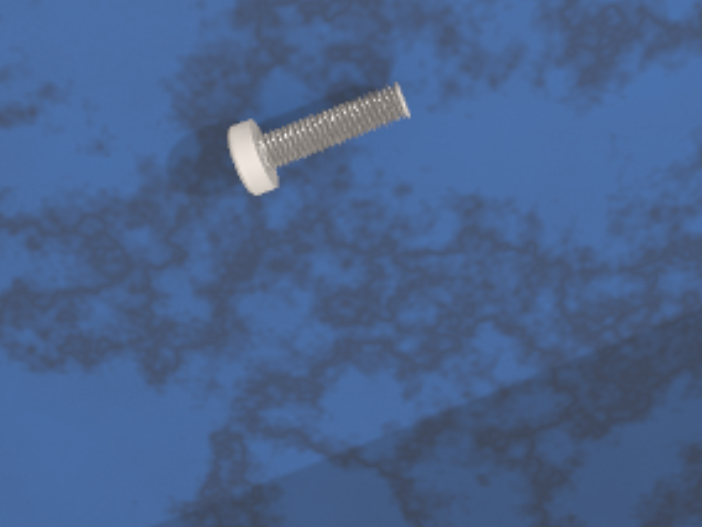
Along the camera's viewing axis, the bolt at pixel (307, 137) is 23 cm out.
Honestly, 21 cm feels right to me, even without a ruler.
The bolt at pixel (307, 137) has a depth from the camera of 23 cm.
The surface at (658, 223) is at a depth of 26 cm.
